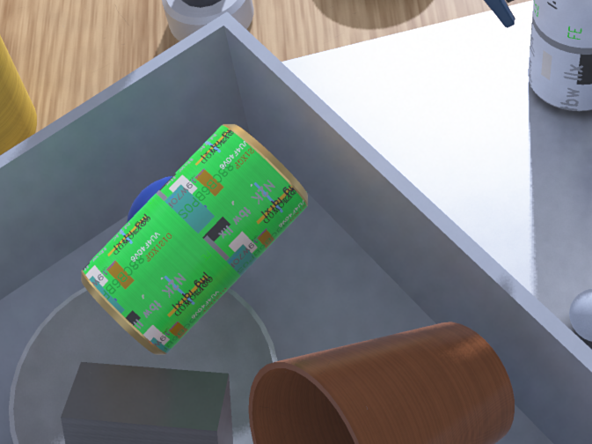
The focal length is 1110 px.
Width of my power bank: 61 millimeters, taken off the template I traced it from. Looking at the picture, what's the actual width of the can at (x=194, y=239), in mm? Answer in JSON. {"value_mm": 64}
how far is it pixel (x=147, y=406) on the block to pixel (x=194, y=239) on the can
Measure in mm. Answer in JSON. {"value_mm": 95}
